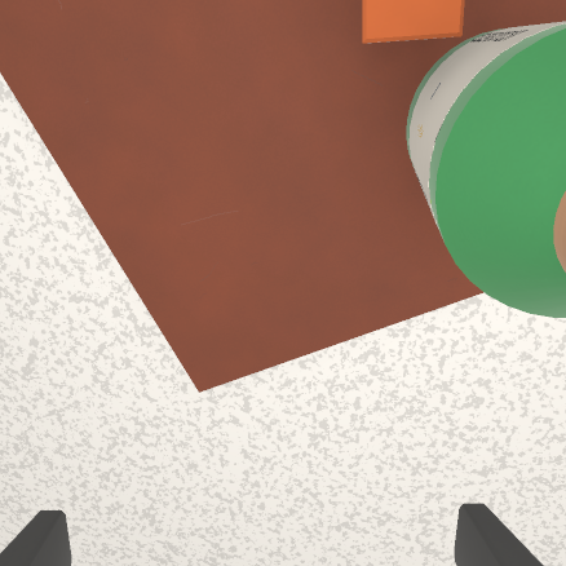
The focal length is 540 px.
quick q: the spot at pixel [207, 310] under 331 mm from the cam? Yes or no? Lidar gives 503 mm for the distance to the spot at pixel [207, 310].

No.

